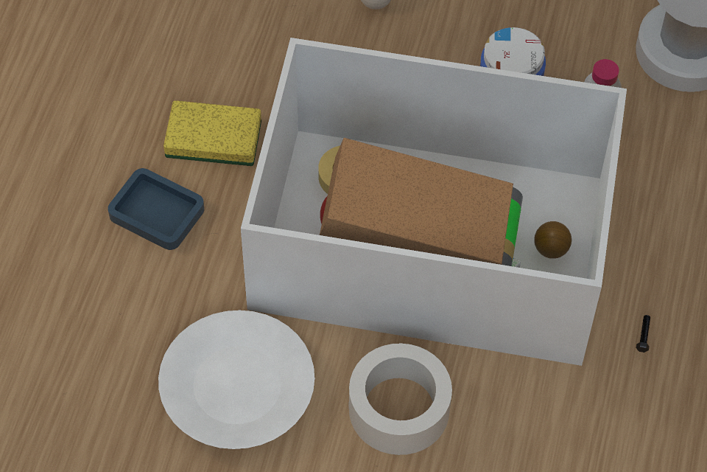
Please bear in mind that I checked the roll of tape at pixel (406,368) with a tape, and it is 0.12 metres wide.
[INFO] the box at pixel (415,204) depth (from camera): 2.09 metres
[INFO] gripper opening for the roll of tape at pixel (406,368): 0.12 metres
